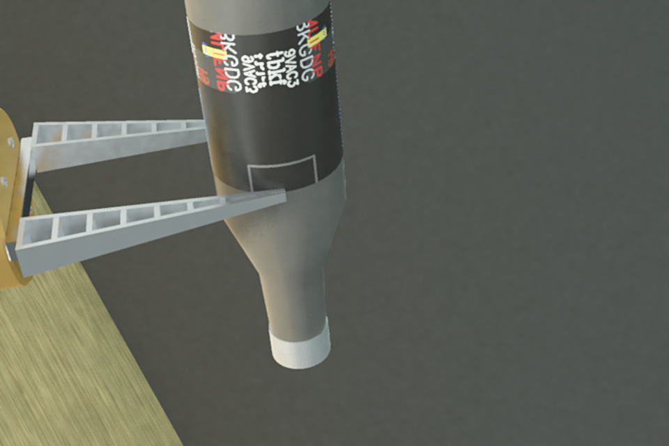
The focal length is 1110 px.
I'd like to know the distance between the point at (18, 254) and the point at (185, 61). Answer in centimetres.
Straight line: 124.5 cm.
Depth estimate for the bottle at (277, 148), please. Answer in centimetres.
47 cm from the camera.
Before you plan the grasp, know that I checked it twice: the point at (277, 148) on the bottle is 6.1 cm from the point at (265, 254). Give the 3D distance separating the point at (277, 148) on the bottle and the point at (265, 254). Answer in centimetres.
Straight line: 6.1 cm.
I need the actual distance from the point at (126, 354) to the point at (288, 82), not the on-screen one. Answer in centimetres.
It comes to 113.7 cm.
